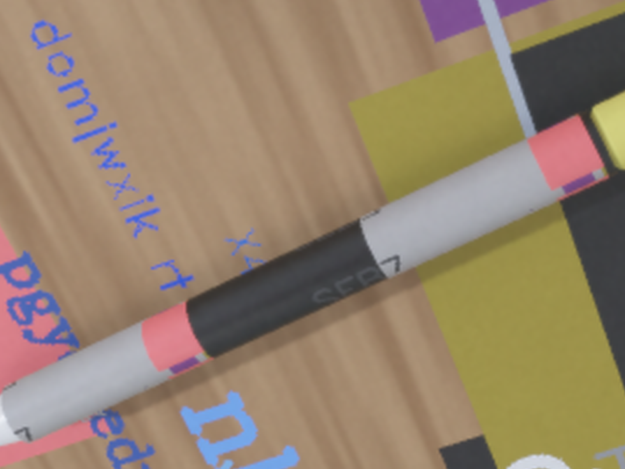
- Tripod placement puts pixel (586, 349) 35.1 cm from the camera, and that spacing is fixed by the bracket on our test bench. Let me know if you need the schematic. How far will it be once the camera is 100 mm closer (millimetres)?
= 251
